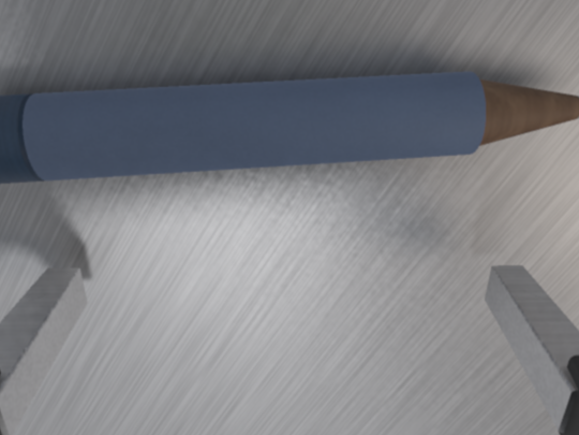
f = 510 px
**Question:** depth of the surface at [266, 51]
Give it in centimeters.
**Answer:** The camera is 11.8cm from the surface at [266, 51].

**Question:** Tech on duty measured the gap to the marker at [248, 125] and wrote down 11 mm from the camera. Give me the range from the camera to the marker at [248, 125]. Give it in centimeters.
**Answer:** Roughly 10.6cm. The 11 mm figure must have the wrong number or unit.

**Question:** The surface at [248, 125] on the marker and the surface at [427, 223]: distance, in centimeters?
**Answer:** I'd say 6.2cm.

